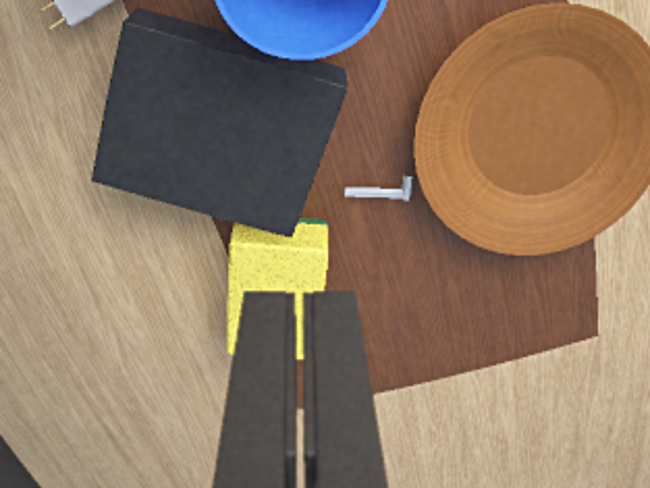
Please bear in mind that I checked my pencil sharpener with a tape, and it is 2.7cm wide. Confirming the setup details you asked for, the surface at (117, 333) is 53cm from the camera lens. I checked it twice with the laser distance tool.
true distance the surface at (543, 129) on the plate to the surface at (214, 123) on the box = 22.1cm
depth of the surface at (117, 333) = 53cm
